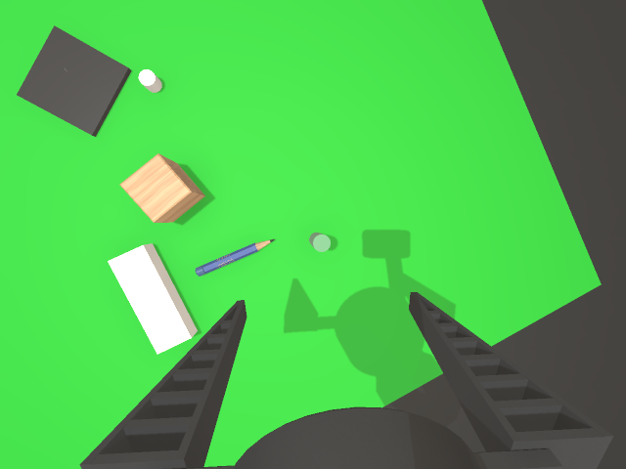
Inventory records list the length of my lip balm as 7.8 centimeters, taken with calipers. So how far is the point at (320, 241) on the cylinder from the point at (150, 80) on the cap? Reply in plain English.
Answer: Straight-line distance, the point at (320, 241) on the cylinder to the point at (150, 80) on the cap: 23.1 centimeters.
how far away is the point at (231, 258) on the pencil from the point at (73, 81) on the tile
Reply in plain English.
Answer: The direct distance between the point at (73, 81) on the tile and the point at (231, 258) on the pencil works out to 23.4 centimeters.
